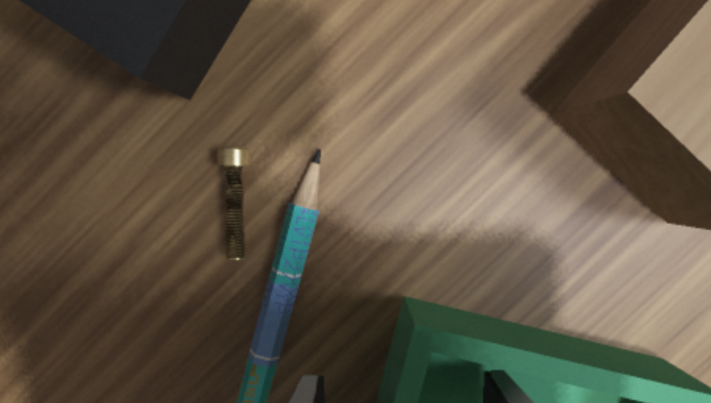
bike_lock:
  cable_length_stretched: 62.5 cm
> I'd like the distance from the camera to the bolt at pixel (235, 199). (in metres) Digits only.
0.144
